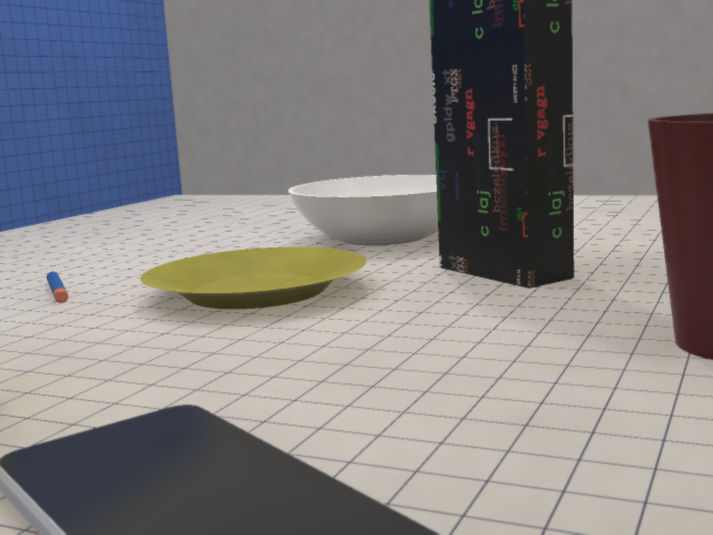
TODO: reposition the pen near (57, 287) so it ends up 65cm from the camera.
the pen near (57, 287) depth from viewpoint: 57.4cm.
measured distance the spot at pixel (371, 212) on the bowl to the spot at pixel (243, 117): 376.9cm.
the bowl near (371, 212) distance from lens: 66.3cm.
